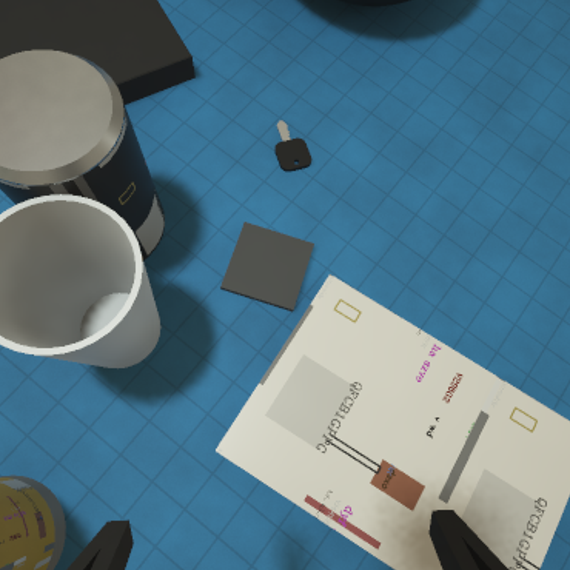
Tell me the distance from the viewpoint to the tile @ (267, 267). 30.3cm.
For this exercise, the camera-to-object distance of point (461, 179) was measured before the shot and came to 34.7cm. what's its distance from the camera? 34.7cm.
